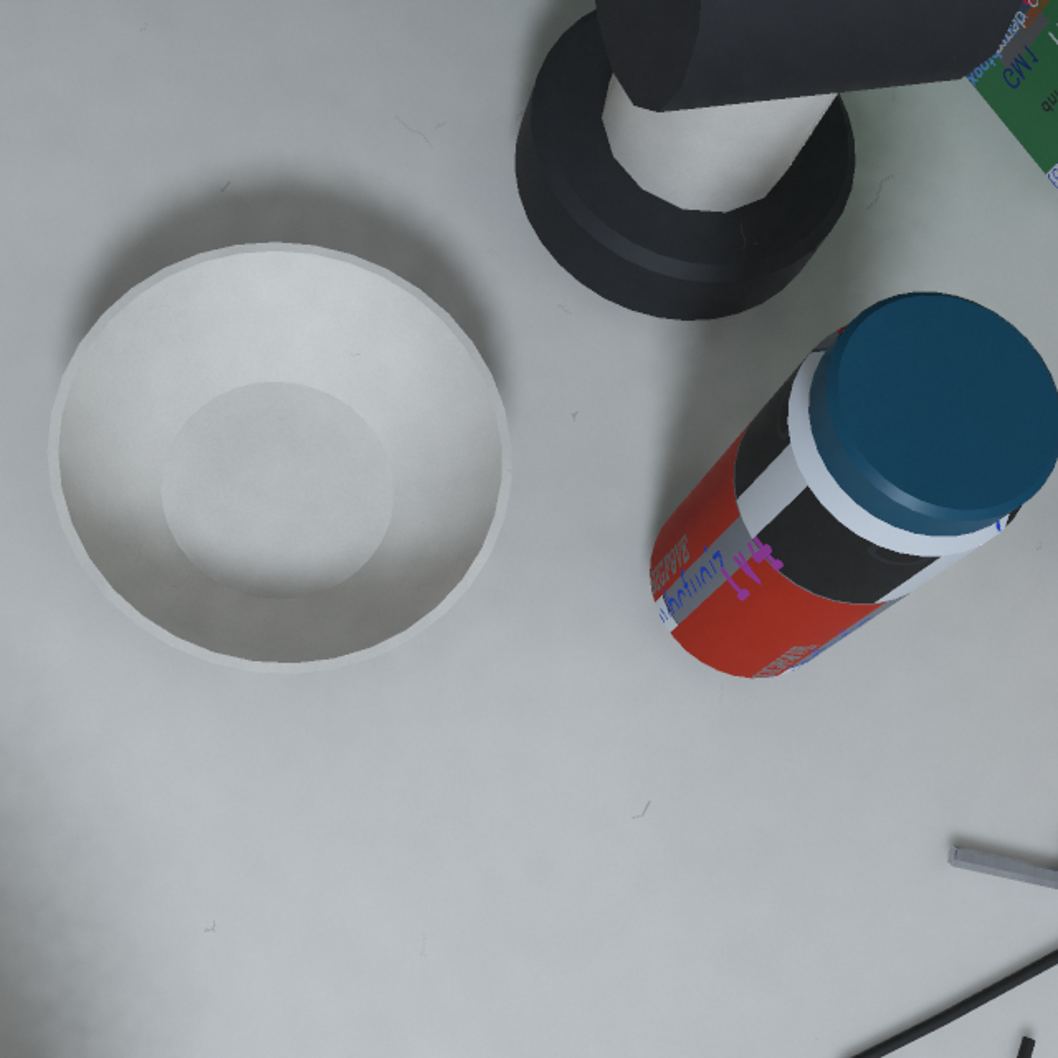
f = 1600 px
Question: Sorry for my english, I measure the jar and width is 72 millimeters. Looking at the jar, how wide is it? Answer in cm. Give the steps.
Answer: Physical size ~ 7.2 cm (from the question)
Answer: 7.2 cm
